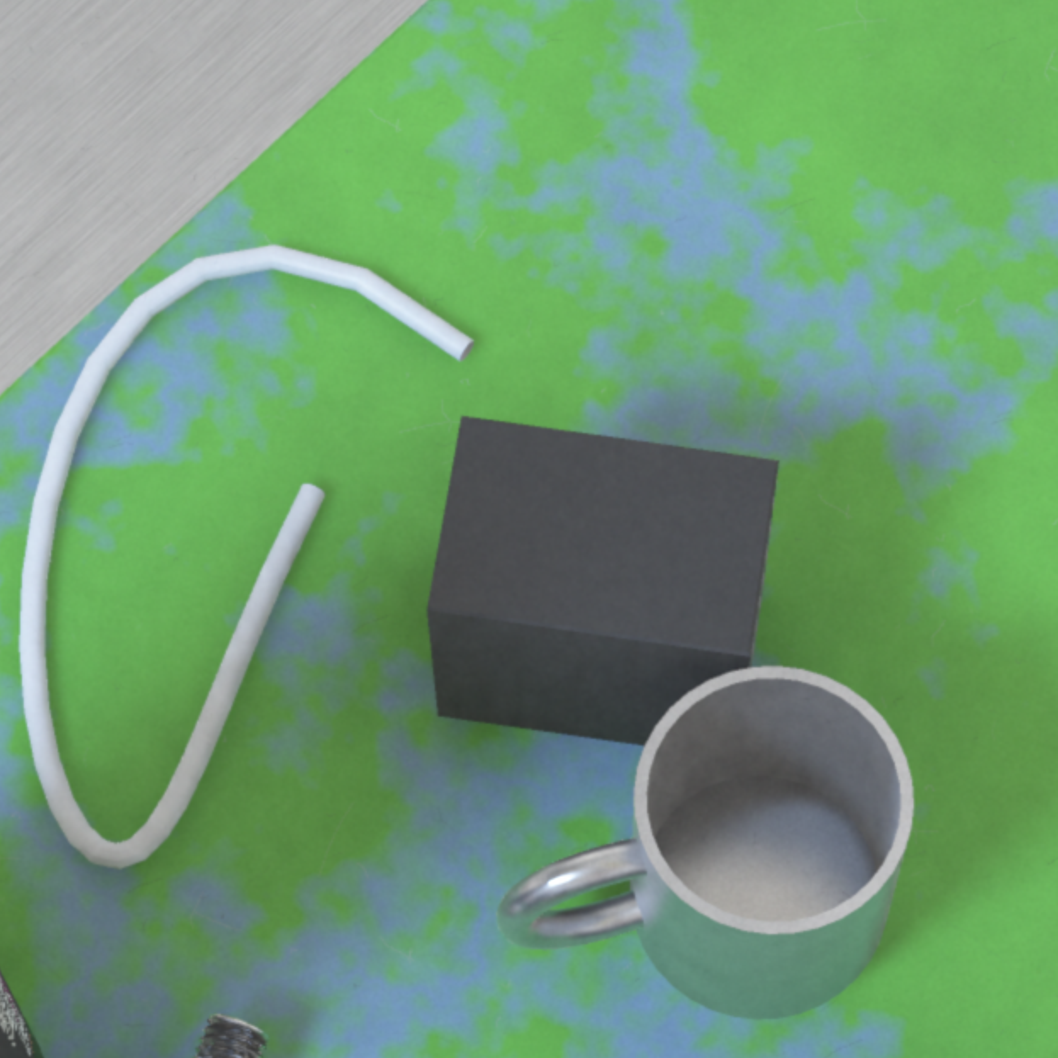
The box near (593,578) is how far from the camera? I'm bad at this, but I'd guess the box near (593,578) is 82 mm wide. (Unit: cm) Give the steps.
True size ~ 8.1 cm
Opposite edges: (435, 563), (759, 610)
Apparent size = sqrt((759 - 435)**2 + (610 - 563)**2) = 327 px
Focal length ~ 4000 px
Depth = focal length * true size / apparent size = 4000 * 8.1 / 327 = 99.1 cm
